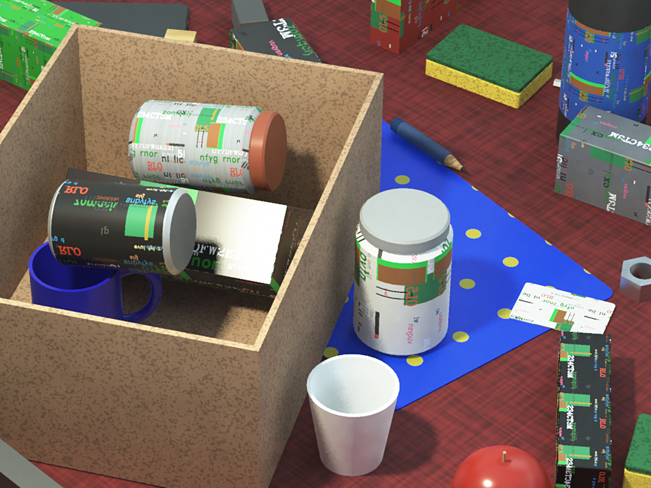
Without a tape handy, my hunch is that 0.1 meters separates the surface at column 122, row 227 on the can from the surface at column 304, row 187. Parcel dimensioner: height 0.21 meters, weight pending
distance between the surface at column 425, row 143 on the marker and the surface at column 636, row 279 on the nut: 0.29 meters
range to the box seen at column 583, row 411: 1.89 meters
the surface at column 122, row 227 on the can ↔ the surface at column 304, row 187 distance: 0.31 meters
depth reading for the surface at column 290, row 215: 2.01 meters
